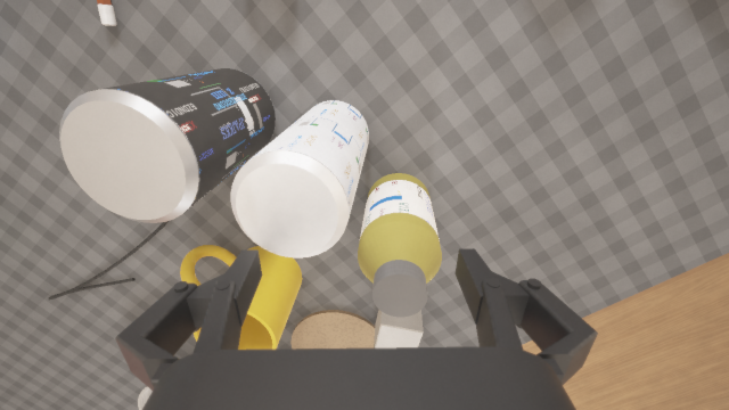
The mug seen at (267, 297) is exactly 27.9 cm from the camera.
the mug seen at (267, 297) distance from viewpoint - 27.9 cm
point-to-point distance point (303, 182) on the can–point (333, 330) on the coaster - 27.2 cm
